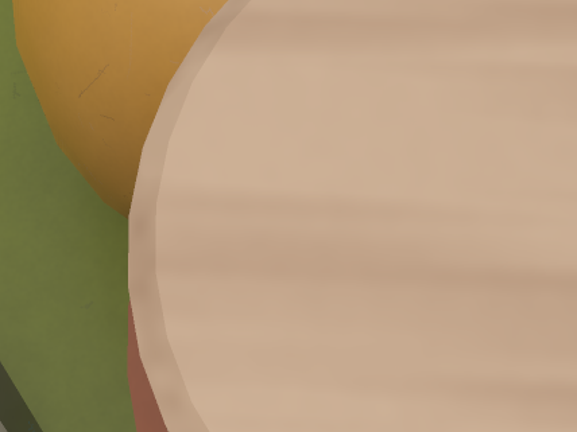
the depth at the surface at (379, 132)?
133 mm
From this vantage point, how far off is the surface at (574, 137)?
132 mm
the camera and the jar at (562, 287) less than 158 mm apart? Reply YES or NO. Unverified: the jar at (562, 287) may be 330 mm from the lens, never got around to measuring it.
YES
